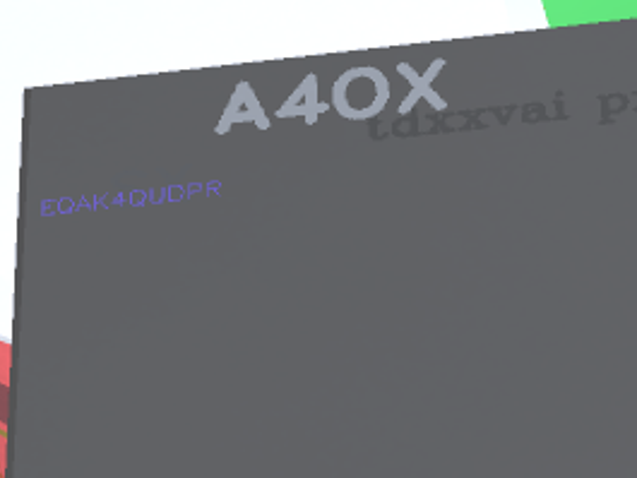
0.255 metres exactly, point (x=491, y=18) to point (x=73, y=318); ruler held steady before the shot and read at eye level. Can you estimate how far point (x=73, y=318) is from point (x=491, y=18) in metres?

0.255 metres

